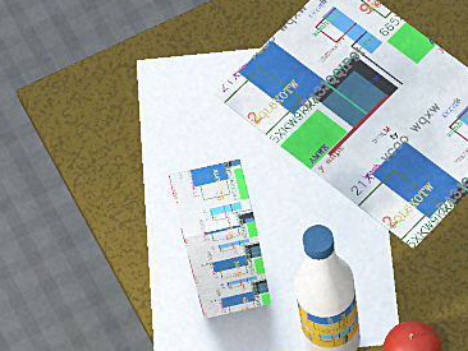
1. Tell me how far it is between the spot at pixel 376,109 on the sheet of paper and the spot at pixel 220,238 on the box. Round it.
Approximately 33 centimetres
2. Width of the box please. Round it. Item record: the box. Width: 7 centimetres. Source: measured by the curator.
7 centimetres
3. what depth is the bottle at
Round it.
Approximately 225 centimetres
